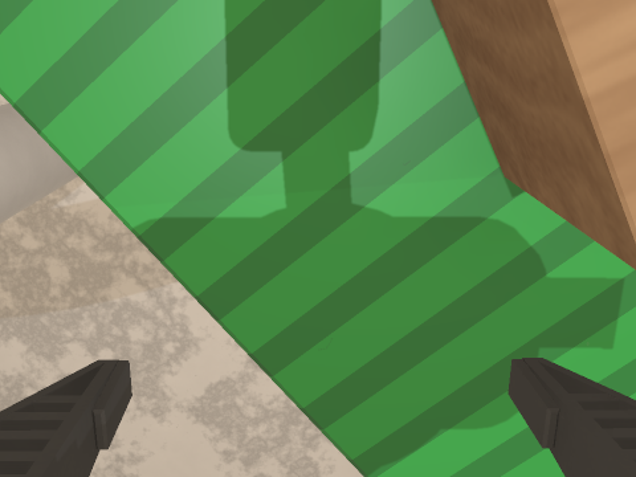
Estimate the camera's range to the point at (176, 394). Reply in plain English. The point at (176, 394) is at a depth of 107.8 centimeters.
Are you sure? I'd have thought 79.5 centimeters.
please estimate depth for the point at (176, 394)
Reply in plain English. The scene depth at the point at (176, 394) is 107.8 centimeters.
